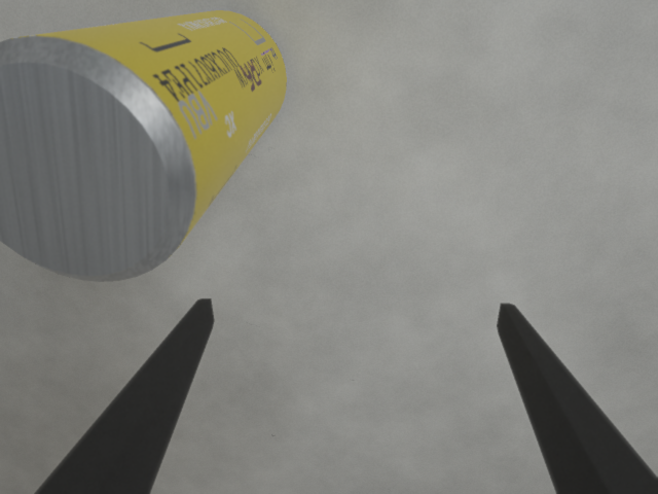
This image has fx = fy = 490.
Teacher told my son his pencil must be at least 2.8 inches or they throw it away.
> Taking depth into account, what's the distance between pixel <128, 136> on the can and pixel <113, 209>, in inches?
0.6 inches.
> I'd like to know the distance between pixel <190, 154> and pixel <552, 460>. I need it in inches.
3.3 inches.
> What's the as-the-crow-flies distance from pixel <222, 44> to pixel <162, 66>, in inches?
1.9 inches.
